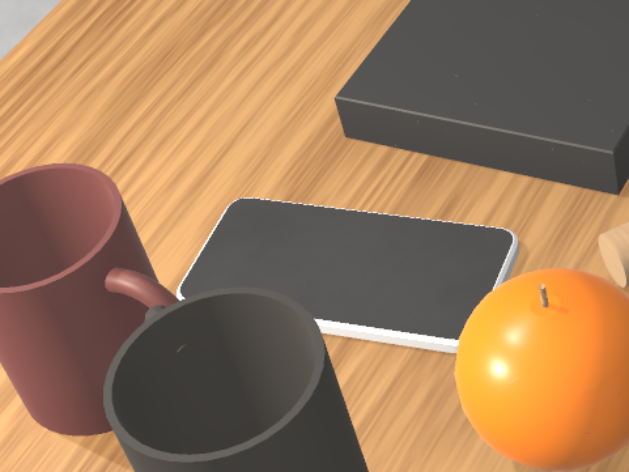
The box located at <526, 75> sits 0.723 meters from the camera.
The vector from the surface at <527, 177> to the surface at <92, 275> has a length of 0.218 meters.
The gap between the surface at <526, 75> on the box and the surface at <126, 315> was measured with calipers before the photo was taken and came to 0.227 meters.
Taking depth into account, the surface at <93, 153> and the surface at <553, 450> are 0.34 meters apart.
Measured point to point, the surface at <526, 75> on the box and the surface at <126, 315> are 0.227 meters apart.
